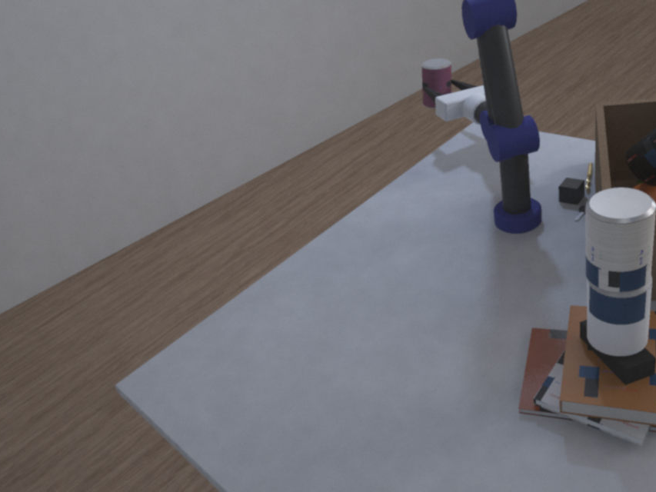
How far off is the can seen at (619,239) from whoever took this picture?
73.4 centimeters.
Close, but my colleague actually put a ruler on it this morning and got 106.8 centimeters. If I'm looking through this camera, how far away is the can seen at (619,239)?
106.8 centimeters.
